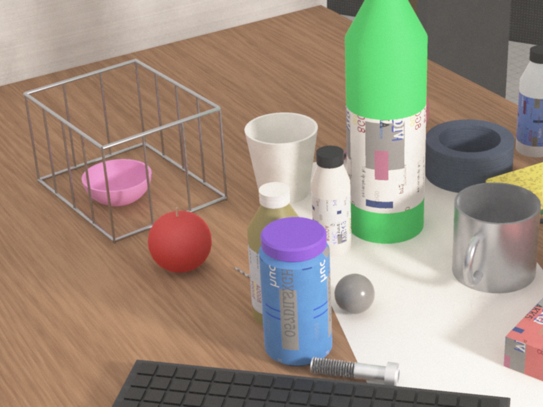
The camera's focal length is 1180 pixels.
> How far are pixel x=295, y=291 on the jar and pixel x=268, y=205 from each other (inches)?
~3.9 inches
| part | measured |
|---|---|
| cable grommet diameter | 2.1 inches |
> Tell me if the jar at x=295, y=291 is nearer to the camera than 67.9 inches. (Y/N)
Y
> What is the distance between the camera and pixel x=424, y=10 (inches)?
~112.4 inches
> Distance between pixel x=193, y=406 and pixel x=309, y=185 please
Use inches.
~17.1 inches
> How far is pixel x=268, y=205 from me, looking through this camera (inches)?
~45.4 inches
